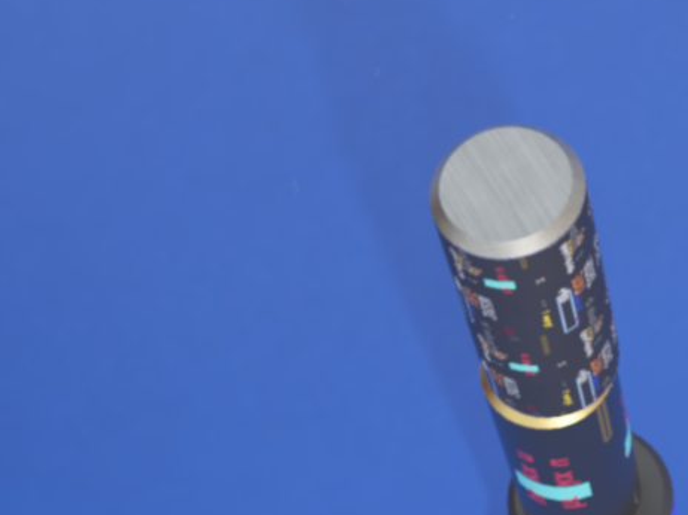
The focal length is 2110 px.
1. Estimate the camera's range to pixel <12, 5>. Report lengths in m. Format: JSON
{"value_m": 1.334}
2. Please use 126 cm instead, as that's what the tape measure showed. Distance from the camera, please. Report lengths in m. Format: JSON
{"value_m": 1.26}
